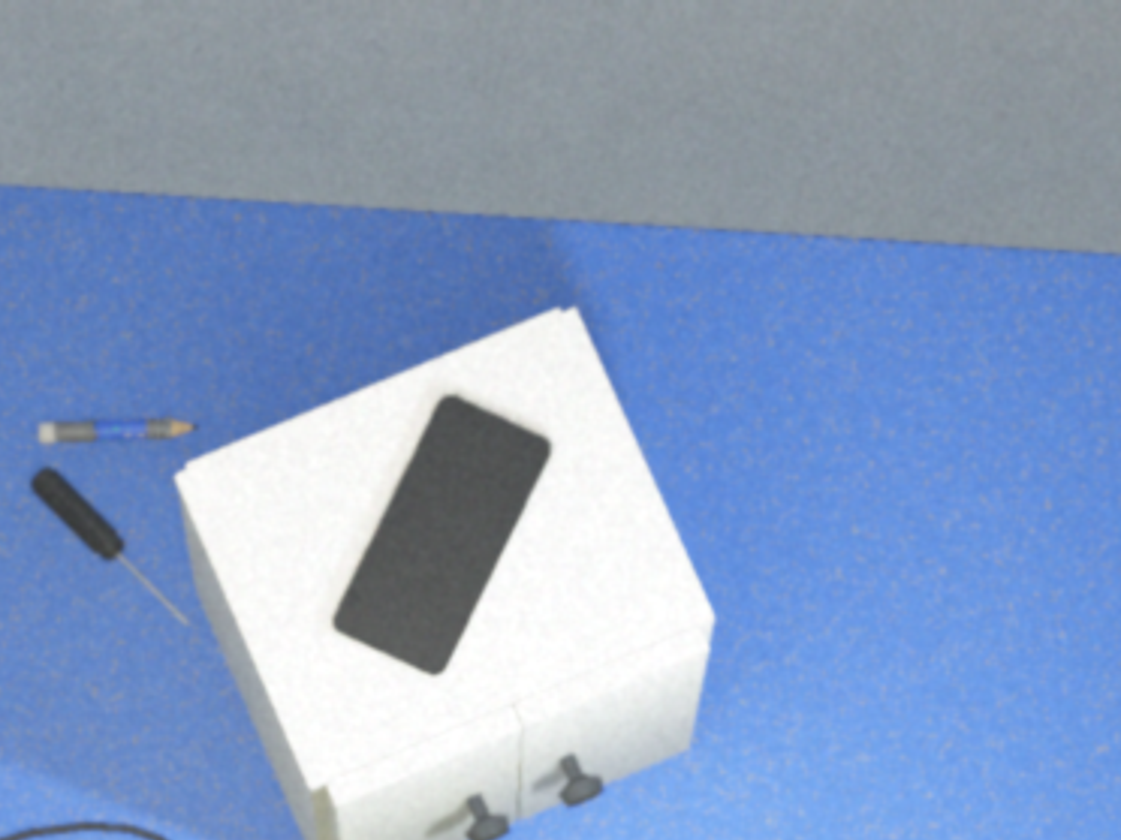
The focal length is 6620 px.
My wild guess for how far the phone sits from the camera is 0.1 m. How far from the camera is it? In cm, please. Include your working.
Real size: about 15.7 cm
Endpoints: (382, 658), (502, 414)
Apparent size = sqrt((502 - 382)^2 + (658 - 414)^2) = 272 px
Depth = focal length * real size / apparent size = 6620 * 15.7 / 272 = 382.1 cm
